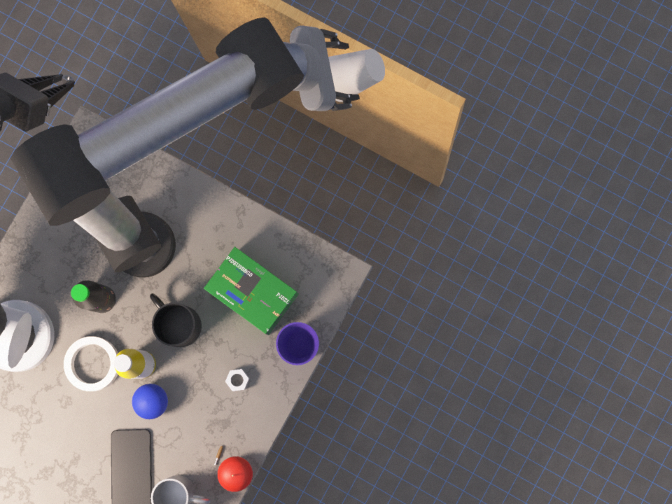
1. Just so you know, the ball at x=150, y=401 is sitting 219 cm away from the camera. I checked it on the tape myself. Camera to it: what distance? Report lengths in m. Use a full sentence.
Measured from the camera, the ball at x=150, y=401 is 2.19m away.
